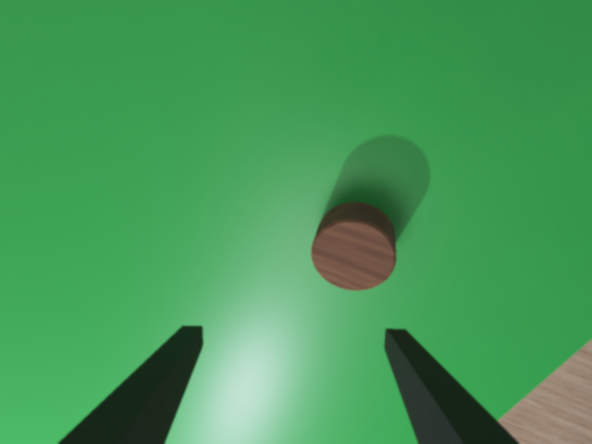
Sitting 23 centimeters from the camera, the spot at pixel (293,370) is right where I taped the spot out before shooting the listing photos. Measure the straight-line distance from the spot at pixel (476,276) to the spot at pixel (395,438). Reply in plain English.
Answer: A straight line from the spot at pixel (476,276) to the spot at pixel (395,438) would be 14.4 centimeters long.
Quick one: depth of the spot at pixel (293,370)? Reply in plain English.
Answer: Seen from the camera, the spot at pixel (293,370) lies at a depth of 23 centimeters.
